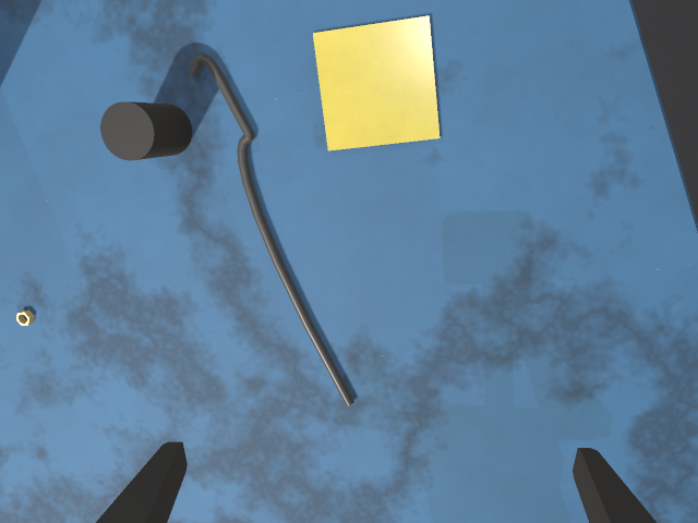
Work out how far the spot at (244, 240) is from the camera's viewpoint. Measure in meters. About 0.376 m.
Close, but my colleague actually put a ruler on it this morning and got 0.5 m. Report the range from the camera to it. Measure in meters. 0.5 m.
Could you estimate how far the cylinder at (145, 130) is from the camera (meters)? About 0.428 m.
